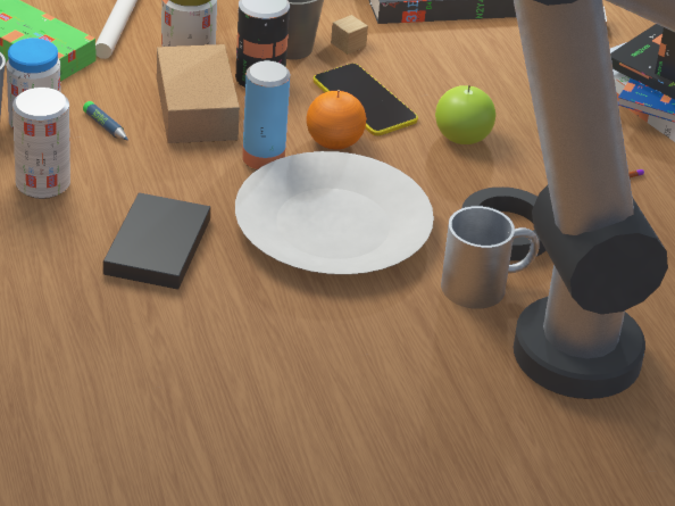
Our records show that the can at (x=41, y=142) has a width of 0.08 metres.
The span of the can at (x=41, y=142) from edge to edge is 0.08 metres.
